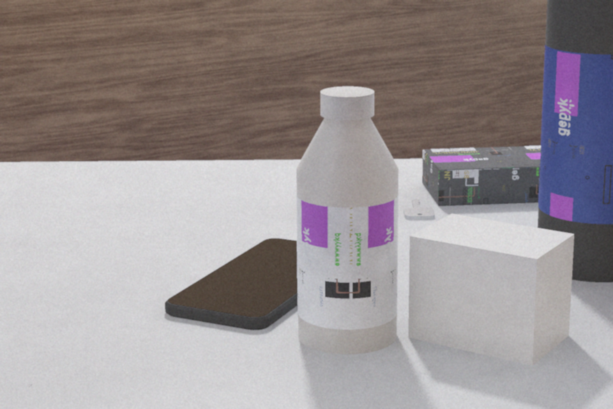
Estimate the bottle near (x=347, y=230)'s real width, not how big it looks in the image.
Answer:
2.2 inches
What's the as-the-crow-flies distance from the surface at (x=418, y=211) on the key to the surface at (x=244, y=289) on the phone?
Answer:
8.8 inches
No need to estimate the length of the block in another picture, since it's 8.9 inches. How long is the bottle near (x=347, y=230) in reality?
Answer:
5.9 inches
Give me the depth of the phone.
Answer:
31.5 inches
